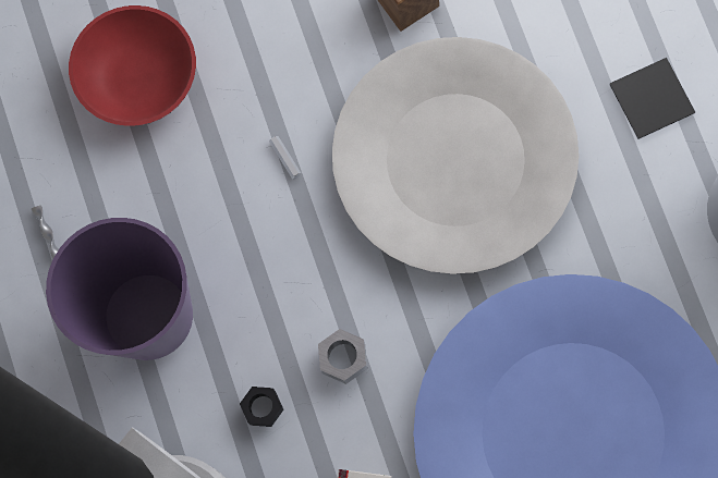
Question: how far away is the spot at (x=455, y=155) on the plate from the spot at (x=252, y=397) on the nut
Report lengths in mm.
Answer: roughly 228 millimetres

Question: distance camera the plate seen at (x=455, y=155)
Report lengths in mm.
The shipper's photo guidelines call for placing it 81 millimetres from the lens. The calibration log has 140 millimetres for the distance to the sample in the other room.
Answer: I'd say 1145 millimetres.

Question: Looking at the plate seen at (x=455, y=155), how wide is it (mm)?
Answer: Close to 176 millimetres.

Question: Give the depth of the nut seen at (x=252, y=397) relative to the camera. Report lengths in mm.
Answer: Somewhere near 1096 millimetres.

